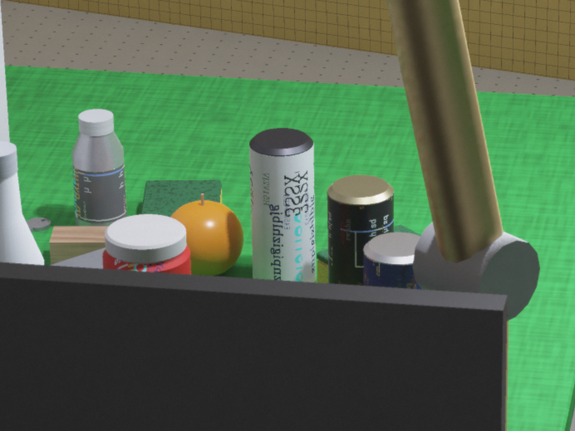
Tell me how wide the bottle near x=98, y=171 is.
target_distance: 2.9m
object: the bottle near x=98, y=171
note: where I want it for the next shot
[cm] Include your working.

Distance from the camera ~ 252.1 cm
Edge pixels: (72, 169), (123, 166)
Size in the image = sqrt((123 - 72)**2 + (169 - 166)**2) = 51 px
Focal length ~ 2900 px
True size = distance from the camera * size in the image / focal length = 252.1 * 51 / 2900 = 4.4 cm
